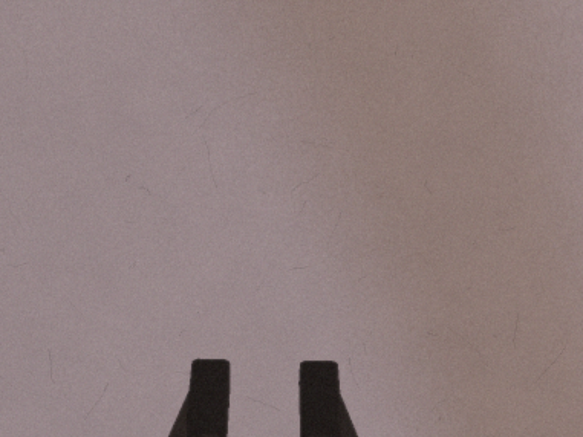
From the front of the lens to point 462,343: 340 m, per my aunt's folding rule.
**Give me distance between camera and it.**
I think there's been a mix-up: it looks like 345 mm, not 340 m.

